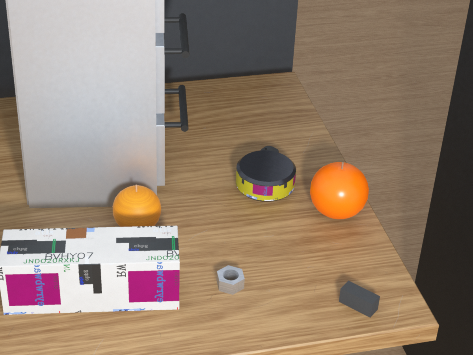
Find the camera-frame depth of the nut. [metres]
1.255 m

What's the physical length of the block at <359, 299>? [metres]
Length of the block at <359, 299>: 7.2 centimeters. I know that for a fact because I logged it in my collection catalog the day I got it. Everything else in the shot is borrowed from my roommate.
0.072 m

